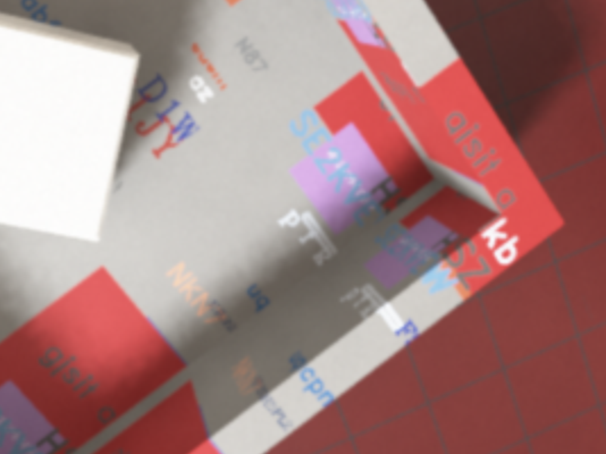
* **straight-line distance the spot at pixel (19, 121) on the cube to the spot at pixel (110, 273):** 46mm
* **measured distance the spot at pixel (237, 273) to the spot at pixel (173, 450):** 40mm
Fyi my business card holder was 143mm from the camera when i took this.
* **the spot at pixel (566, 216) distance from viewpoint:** 216mm
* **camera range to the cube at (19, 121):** 157mm
